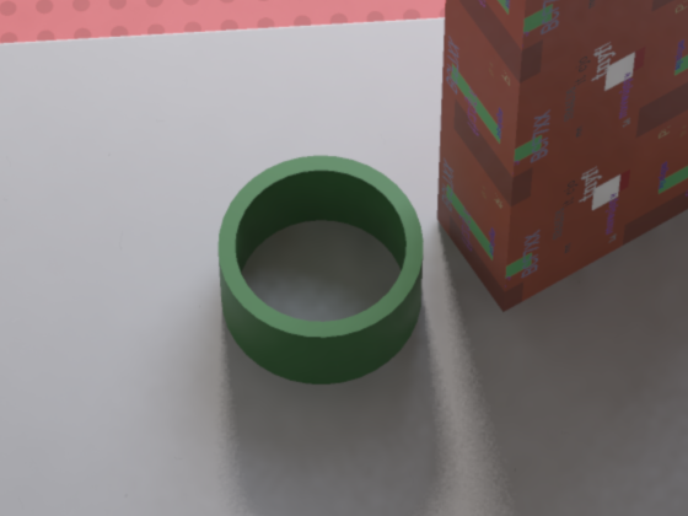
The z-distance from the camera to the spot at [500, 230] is 1.82m.
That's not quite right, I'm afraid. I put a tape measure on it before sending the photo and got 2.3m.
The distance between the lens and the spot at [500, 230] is 2.3m.
